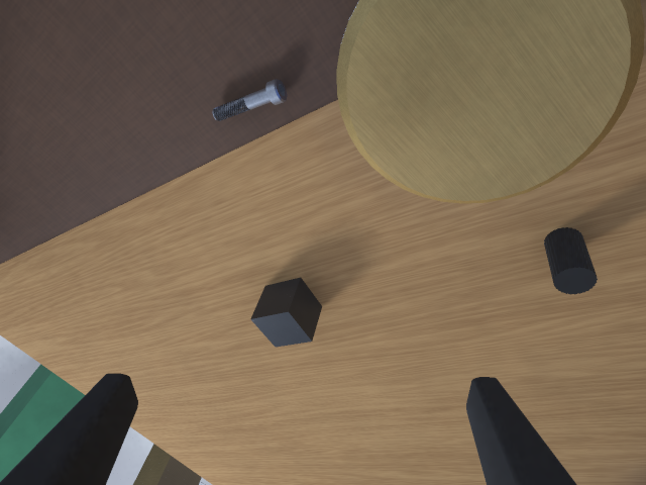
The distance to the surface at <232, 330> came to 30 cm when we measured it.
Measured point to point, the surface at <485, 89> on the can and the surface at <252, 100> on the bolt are 9.1 cm apart.
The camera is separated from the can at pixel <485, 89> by 12.4 cm.
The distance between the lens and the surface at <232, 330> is 30 cm.
